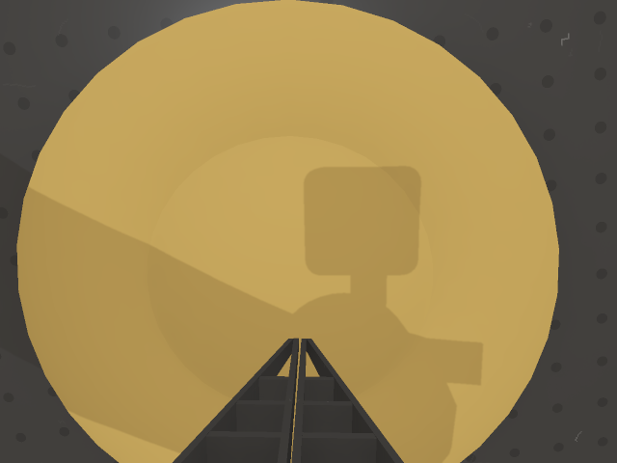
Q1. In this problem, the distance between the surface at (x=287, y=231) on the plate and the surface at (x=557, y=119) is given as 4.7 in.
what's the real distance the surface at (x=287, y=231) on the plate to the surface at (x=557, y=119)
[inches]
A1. 4.7

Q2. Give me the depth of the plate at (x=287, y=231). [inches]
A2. 6.8

